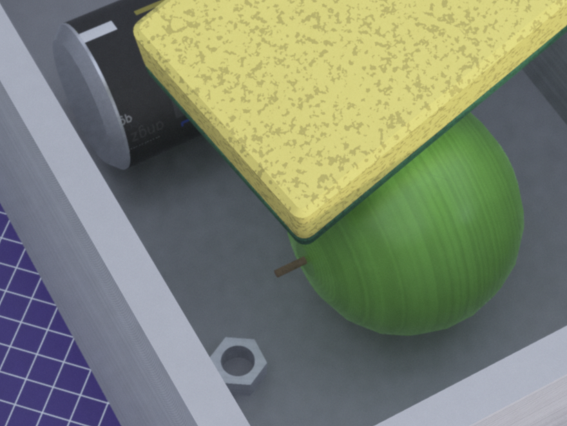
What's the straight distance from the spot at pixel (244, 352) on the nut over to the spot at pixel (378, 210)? It's about 7.6 cm.
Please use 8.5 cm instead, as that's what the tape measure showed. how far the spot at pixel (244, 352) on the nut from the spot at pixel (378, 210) Using the given value, 8.5 cm.
